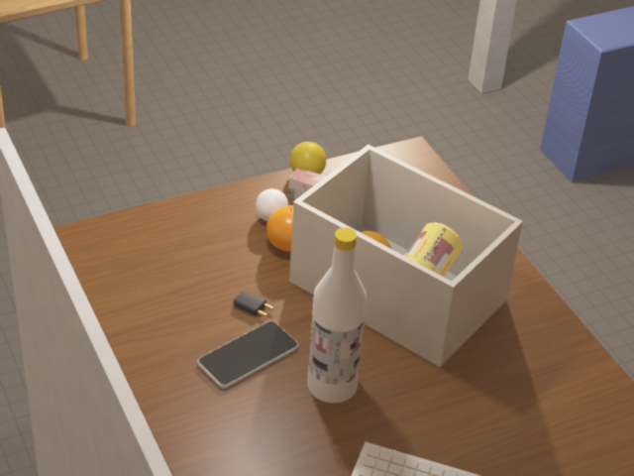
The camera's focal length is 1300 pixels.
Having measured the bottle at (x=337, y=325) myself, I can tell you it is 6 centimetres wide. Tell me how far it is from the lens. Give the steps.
Physical span ≈ 6.0 cm, as given
Opposite edges: (313, 313), (363, 316)
Apparent span = sqrt((363 - 313)^2 + (316 - 313)^2) = 50 px
Distance from the camera = focal length * physical span / apparent span = 1300 * 6.0 / 50 = 156.0 cm
